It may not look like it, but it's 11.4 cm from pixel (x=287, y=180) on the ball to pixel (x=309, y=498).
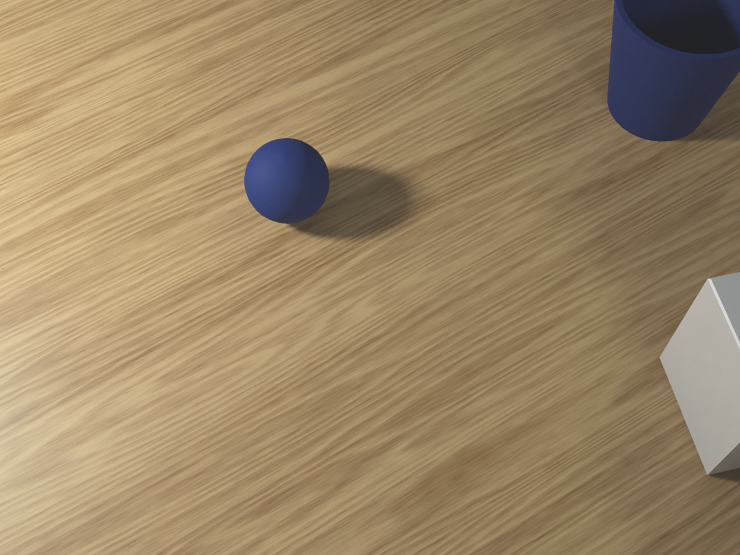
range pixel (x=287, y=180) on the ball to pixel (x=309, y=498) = 11.4 cm
